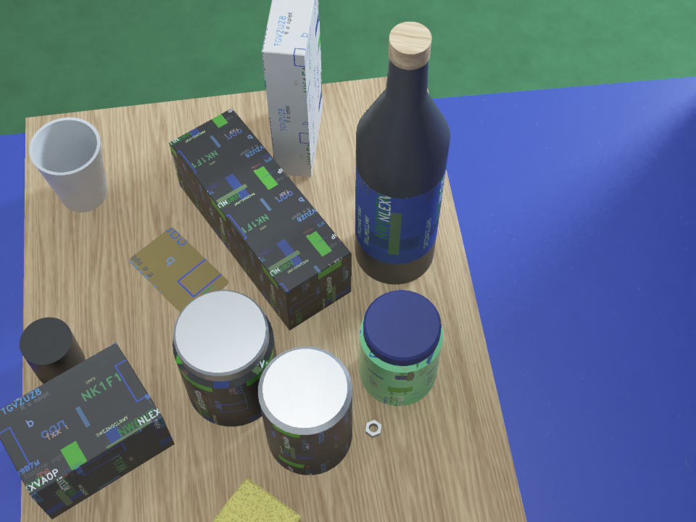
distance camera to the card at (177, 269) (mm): 979
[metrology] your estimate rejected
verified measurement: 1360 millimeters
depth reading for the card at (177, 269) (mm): 1360
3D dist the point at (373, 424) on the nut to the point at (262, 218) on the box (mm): 287
